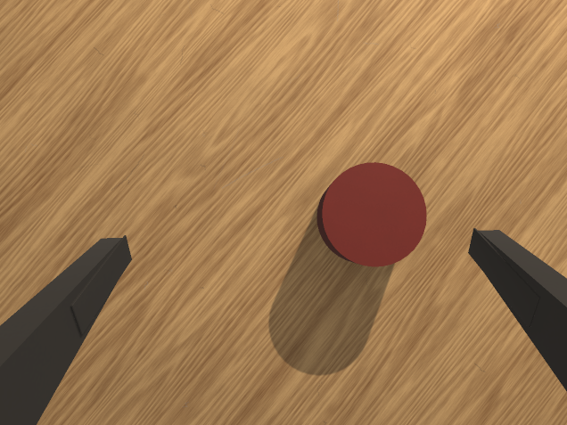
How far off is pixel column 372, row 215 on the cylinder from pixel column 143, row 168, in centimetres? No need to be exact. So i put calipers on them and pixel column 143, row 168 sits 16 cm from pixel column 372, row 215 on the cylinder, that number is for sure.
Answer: 16 cm
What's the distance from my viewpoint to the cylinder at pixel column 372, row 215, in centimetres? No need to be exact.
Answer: 23 cm
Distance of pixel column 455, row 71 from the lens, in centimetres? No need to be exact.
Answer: 27 cm
